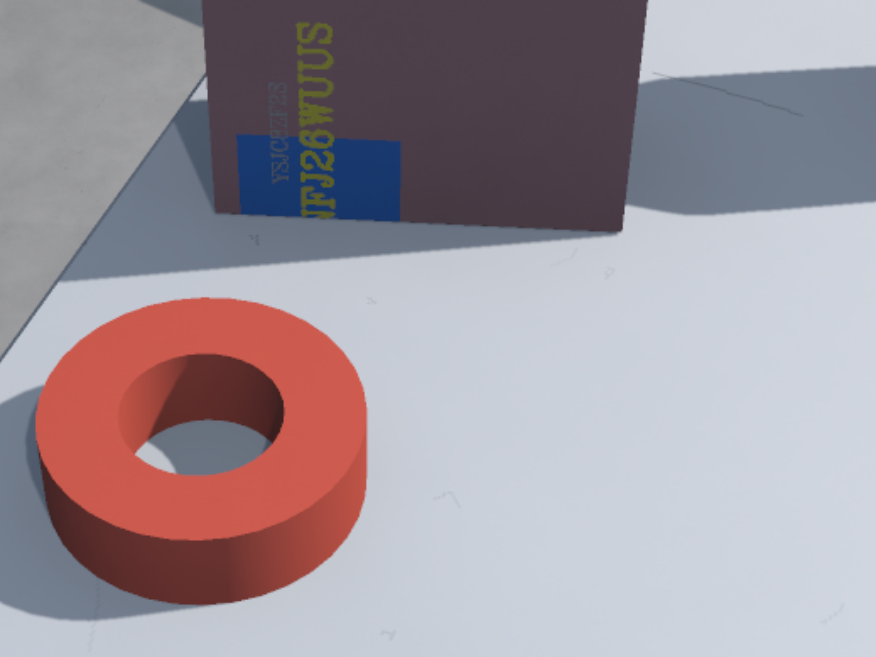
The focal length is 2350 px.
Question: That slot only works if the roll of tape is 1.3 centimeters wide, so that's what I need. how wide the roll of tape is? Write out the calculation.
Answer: Distance ≈ 44.2 cm
Endpoints: (37, 450), (365, 450)
Apparent size = 365 - 37 = 328 px
True size = distance · apparent size / focal length = 44.2 · 328 / 2350 = 6.2 cm
